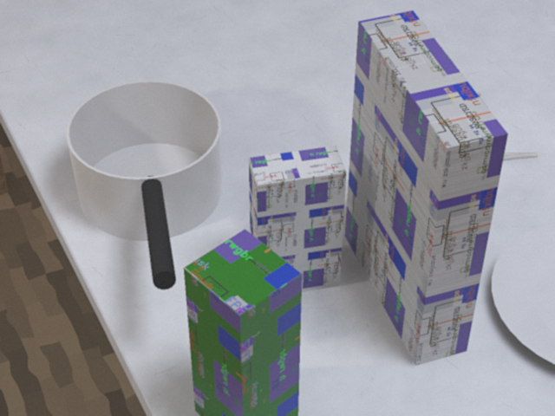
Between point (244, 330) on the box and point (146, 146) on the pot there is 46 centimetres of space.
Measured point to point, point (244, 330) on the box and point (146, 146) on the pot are 46 centimetres apart.
